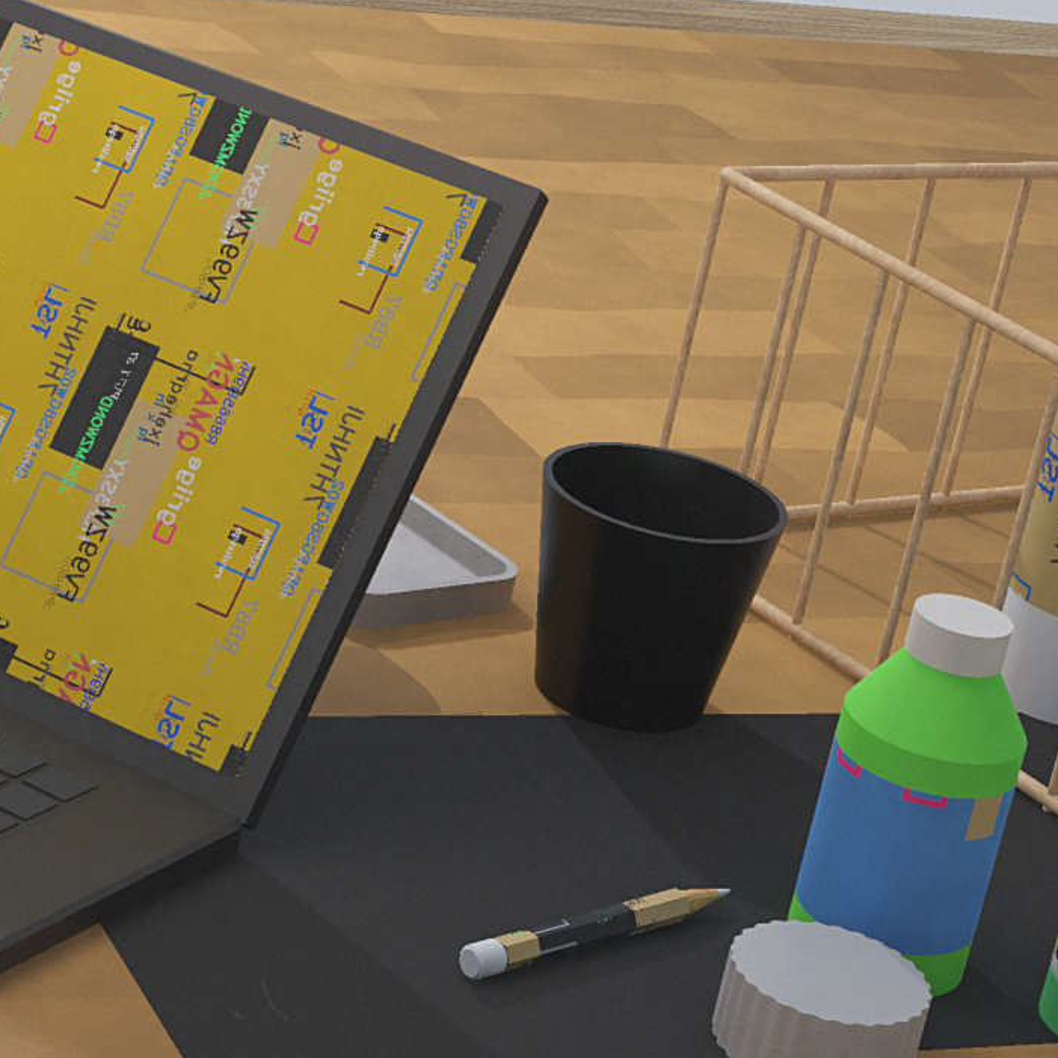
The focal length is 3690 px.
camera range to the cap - 105 centimeters
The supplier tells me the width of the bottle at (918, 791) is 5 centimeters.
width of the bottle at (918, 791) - 5 centimeters
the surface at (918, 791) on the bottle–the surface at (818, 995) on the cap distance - 7 centimeters
